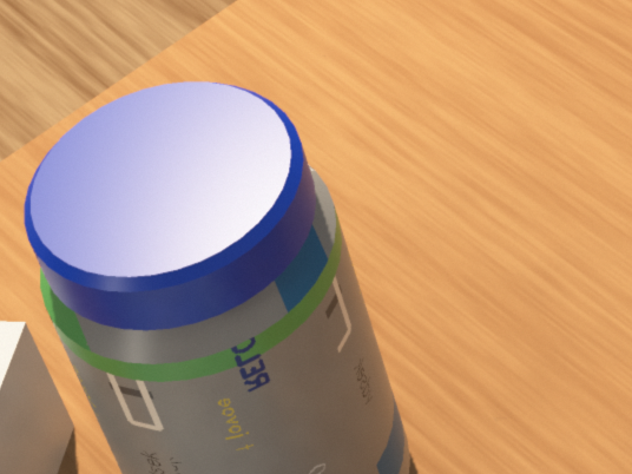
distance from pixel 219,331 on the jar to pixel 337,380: 3.5 cm
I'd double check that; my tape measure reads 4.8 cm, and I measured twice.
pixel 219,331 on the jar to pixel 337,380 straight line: 4.8 cm
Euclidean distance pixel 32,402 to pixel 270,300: 14.1 cm
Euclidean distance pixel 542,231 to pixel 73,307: 20.7 cm
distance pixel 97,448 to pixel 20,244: 10.3 cm
